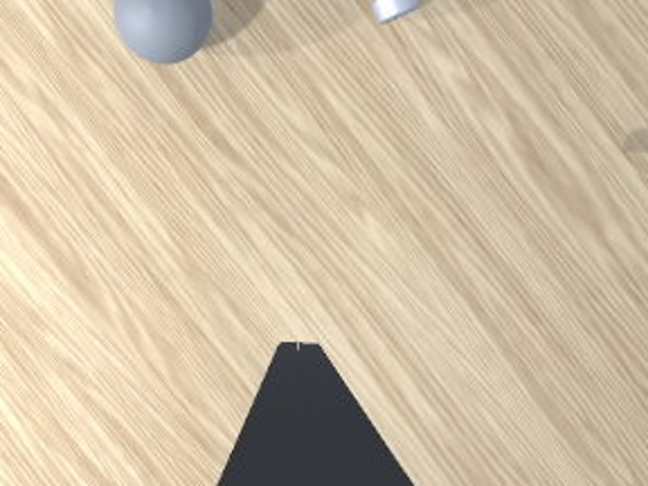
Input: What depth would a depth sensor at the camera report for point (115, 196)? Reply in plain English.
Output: Roughly 28.8 centimetres.
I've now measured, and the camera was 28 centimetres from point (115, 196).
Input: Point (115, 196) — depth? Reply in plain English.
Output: The depth is 28 centimetres.
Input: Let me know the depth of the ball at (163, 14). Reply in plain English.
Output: 22.3 centimetres.
